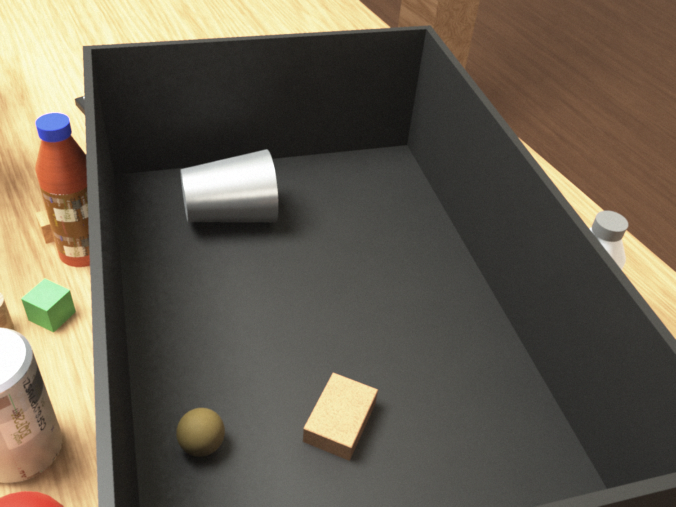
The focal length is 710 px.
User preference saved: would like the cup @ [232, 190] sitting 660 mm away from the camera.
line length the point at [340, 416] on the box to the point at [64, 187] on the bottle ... 342 mm
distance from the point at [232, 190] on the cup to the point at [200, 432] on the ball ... 283 mm
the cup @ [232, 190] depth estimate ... 762 mm
